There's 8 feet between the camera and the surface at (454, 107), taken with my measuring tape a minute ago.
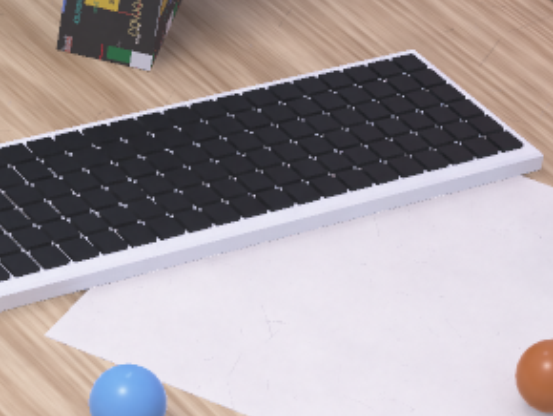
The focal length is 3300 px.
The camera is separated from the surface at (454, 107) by 8 feet.
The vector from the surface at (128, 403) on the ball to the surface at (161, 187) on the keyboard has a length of 1 foot.
